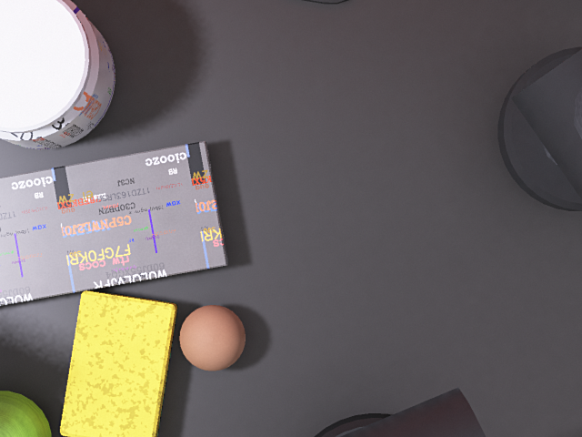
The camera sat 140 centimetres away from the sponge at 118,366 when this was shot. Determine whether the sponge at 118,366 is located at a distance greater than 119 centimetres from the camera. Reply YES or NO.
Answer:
YES
